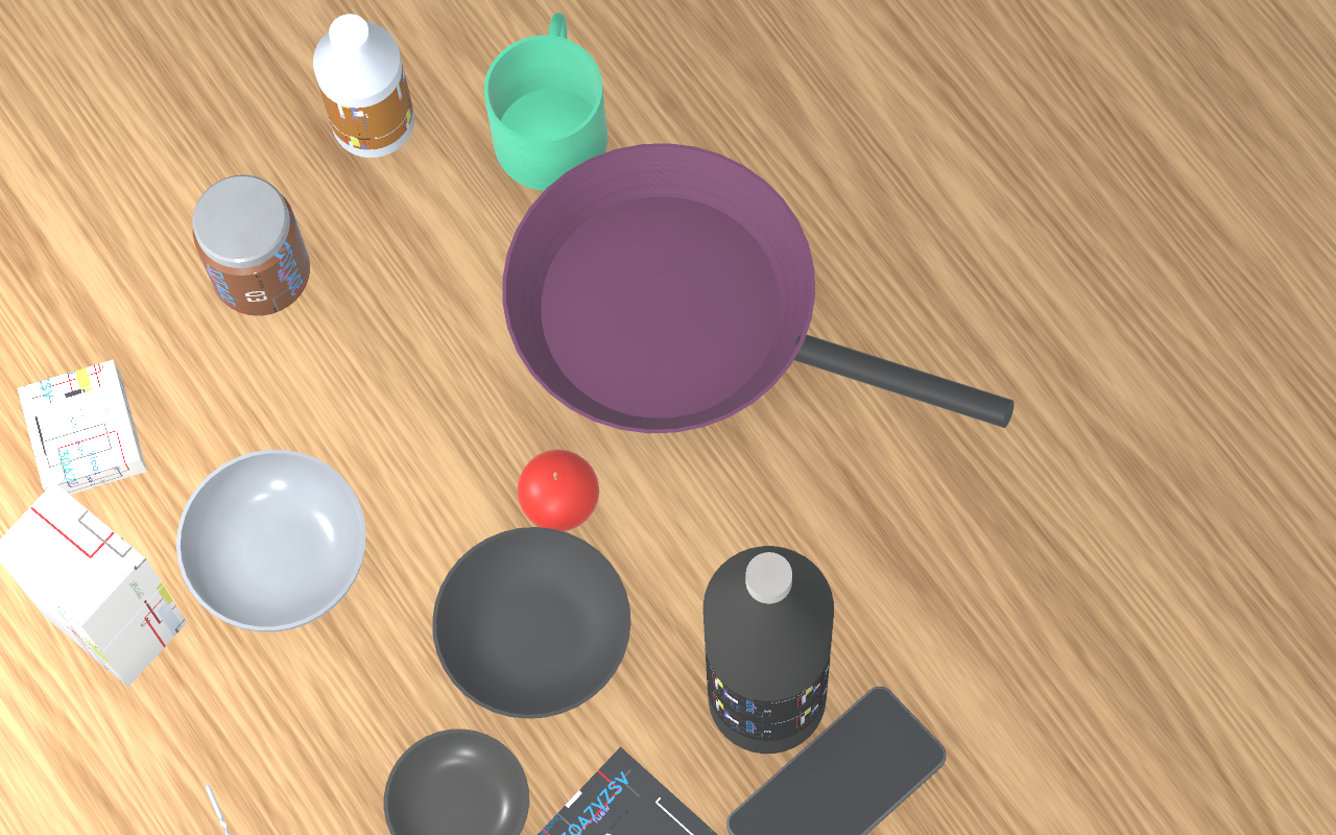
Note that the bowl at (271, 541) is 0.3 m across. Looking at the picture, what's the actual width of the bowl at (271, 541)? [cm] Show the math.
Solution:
Actual size = 30.0 cm (given)
So the width is 30.0 cm.
